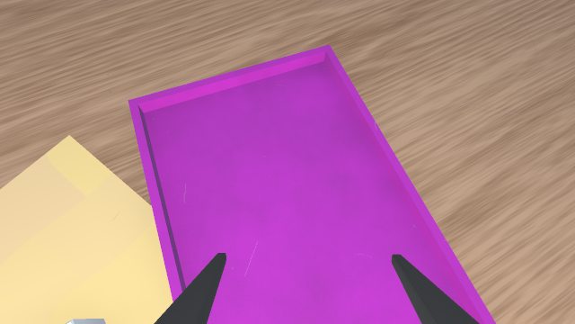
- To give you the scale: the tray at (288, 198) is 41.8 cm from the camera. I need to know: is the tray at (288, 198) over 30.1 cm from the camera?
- yes
